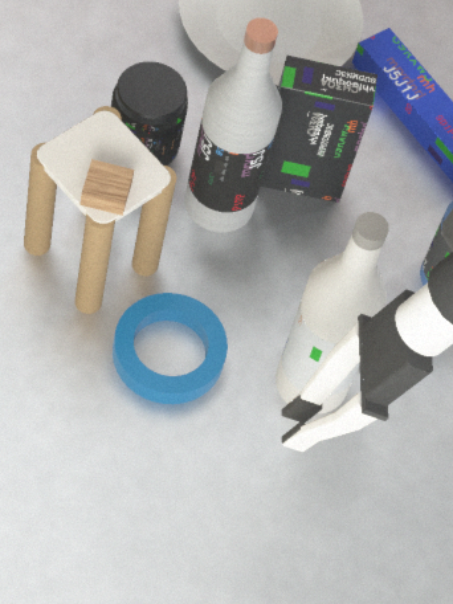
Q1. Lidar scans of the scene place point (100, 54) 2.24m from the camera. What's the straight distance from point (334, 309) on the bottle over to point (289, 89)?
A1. around 0.3m

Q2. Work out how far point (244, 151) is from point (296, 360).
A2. around 0.24m

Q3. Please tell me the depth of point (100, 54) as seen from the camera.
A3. 2.24m

